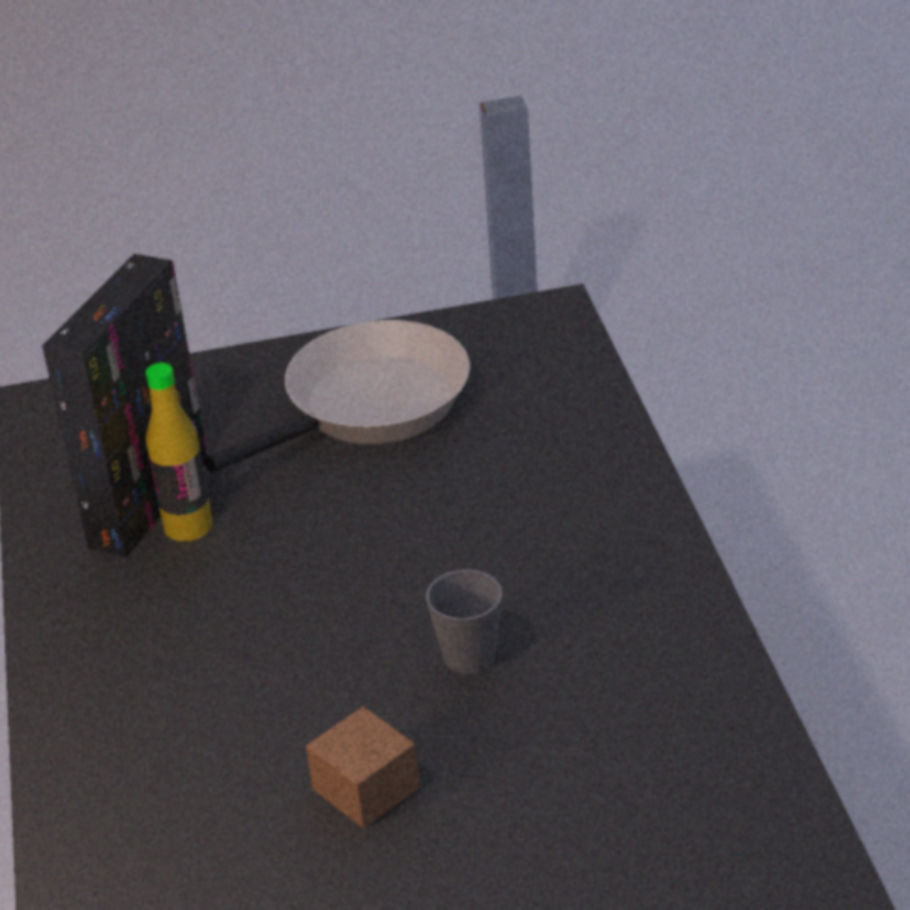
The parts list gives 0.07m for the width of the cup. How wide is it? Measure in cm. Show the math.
True span ≈ 7.0 cm (given)
So the width is 7.0 cm.
